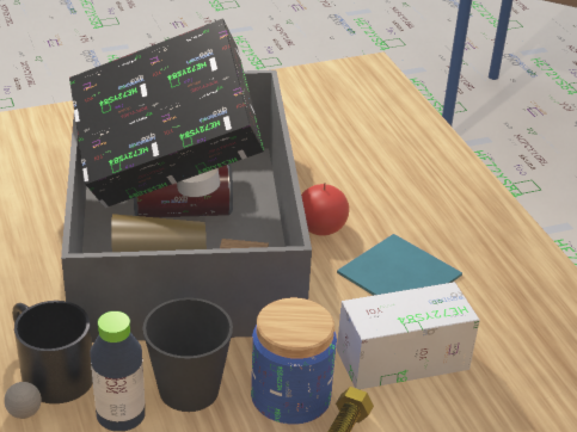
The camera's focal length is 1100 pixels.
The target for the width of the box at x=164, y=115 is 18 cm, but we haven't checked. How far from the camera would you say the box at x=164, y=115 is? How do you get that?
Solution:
Real size: about 20.7 cm
Edge pixels: (79, 143), (246, 84)
Size in the image = sqrt((246 - 79)^2 + (143 - 84)^2) = 177 px
Distance = focal length * real size / size in the image = 1100 * 20.7 / 177 = 128.6 cm
